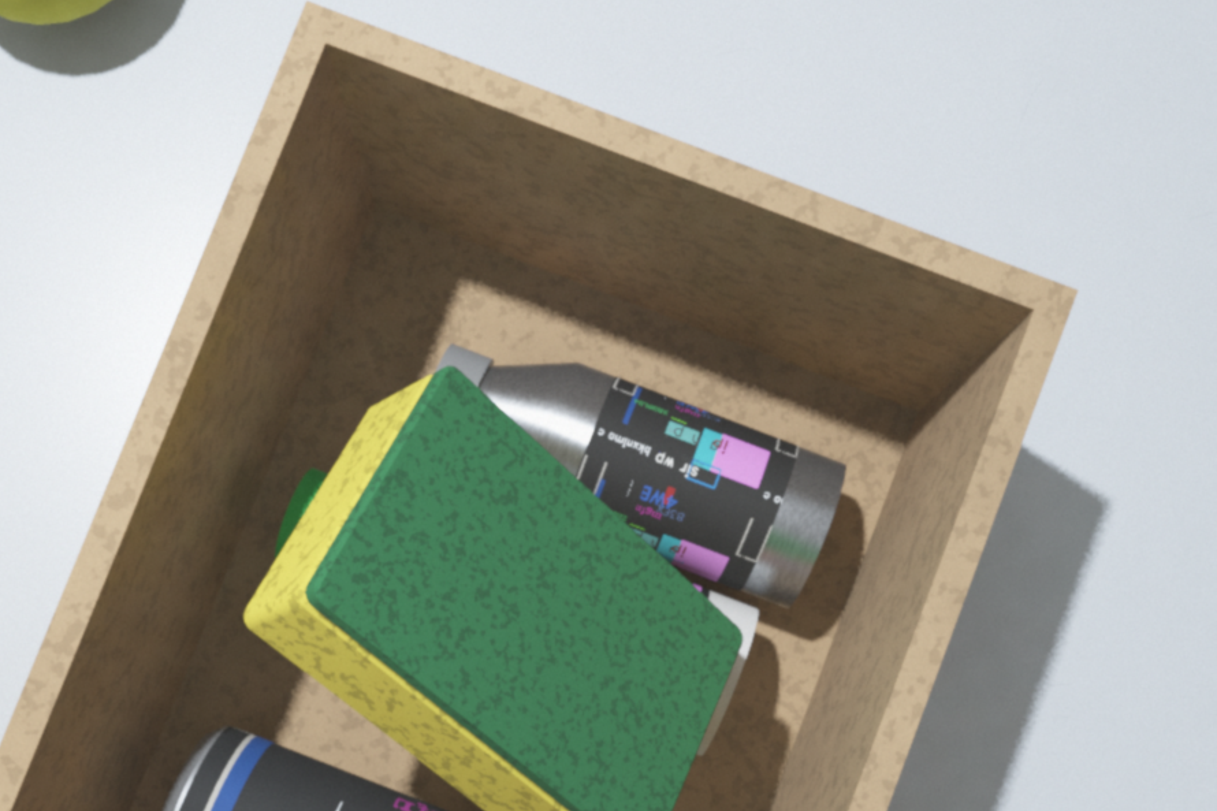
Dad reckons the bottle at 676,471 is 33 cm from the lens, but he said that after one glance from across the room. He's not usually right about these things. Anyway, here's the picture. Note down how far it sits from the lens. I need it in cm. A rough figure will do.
45 cm
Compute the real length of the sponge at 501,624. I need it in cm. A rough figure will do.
11 cm
